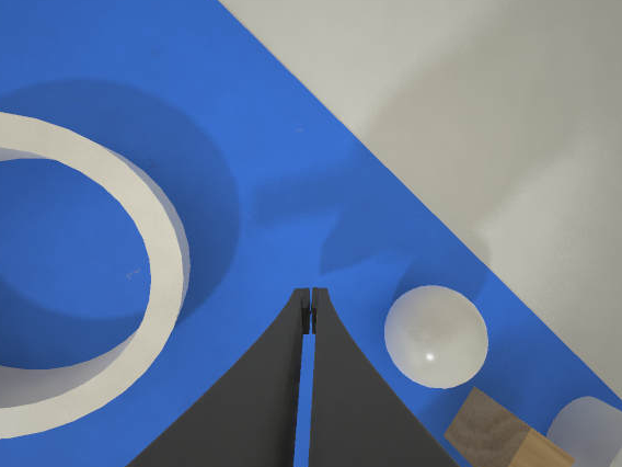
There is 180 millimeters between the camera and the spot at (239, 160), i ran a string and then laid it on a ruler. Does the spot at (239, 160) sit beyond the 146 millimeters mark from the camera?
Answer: Yes
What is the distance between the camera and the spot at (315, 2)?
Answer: Depth: 184 millimeters.
